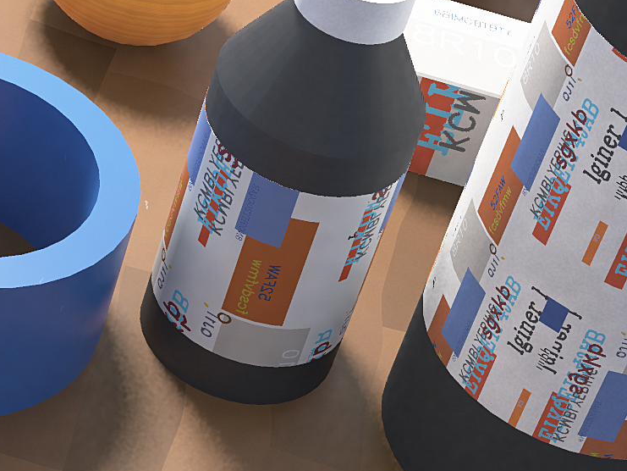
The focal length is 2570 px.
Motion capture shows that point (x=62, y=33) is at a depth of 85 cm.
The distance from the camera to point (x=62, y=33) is 85 cm.
